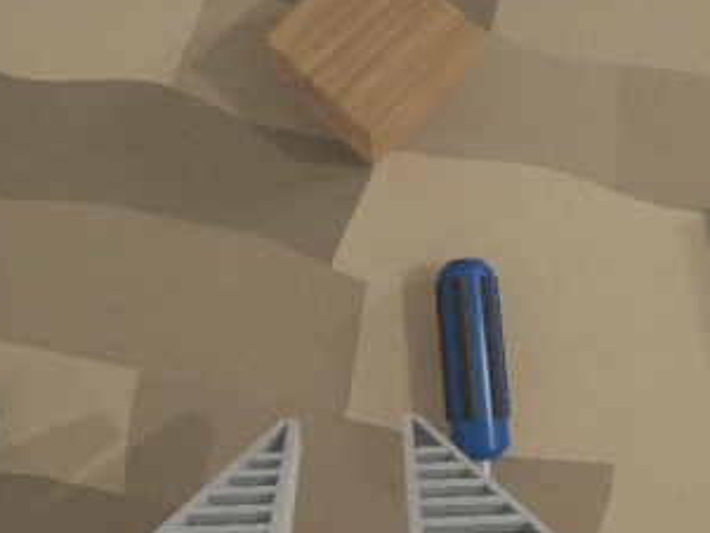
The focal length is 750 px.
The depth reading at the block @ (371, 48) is 0.18 meters.
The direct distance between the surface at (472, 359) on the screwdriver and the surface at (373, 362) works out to 0.03 meters.
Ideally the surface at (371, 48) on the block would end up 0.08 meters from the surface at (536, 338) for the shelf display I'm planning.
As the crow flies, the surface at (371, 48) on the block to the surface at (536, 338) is 0.09 meters.
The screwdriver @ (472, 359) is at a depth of 0.18 meters.
